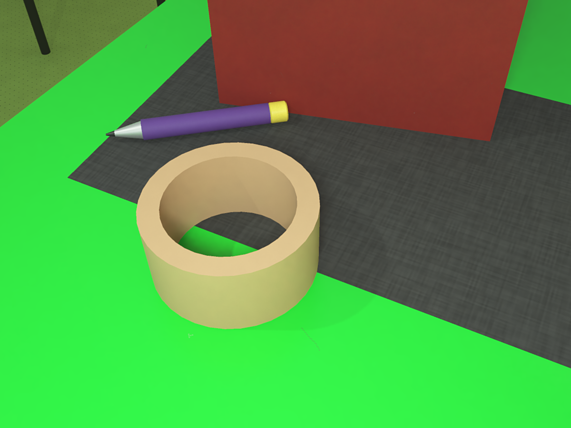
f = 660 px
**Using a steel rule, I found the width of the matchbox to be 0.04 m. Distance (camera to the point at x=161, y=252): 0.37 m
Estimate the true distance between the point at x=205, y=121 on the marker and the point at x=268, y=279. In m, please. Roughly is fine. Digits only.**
0.18

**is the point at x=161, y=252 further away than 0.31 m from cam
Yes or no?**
Yes.

